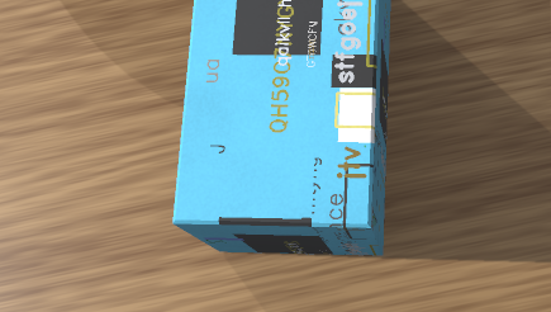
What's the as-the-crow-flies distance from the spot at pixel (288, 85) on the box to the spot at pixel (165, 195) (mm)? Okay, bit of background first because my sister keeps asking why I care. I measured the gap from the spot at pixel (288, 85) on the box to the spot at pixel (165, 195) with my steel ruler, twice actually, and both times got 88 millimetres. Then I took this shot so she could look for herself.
88 mm
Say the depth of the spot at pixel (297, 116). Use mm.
274 mm
